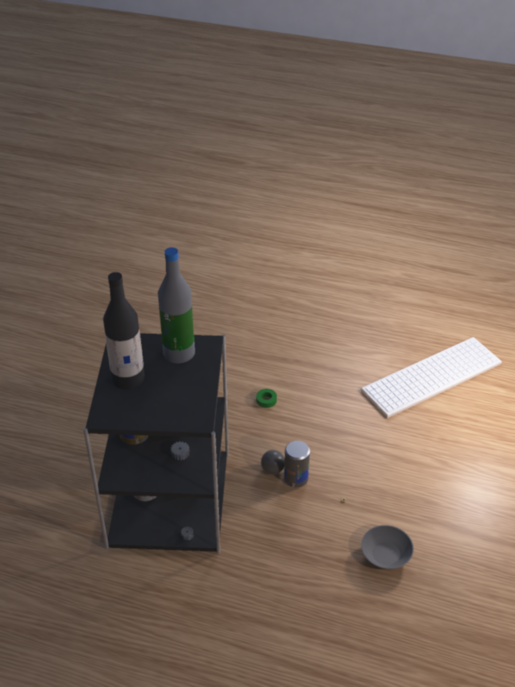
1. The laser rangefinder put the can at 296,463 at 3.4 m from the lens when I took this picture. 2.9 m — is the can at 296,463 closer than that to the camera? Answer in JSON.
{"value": false}
